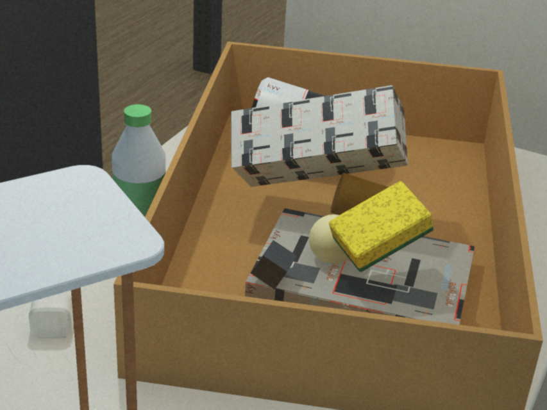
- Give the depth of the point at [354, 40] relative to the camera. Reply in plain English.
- The depth is 64.4 inches.
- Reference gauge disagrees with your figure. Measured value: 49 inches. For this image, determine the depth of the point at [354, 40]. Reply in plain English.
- 49 inches, going by the figure you gave.
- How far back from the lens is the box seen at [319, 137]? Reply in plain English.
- The depth is 33.4 inches.
